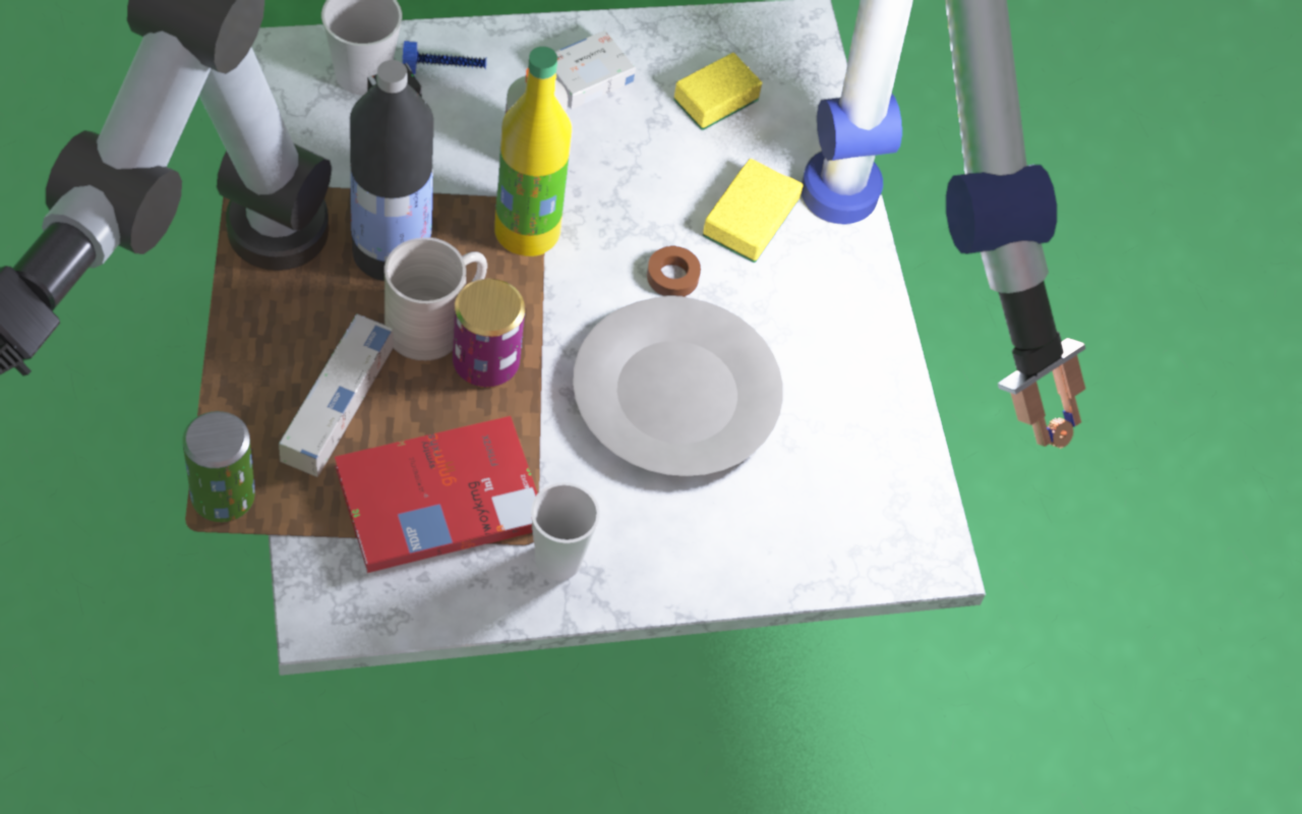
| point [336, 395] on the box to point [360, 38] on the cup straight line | 0.51 meters |
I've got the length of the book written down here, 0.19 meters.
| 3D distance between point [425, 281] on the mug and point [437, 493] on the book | 0.26 meters |
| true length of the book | 0.19 meters |
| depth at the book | 2.3 meters |
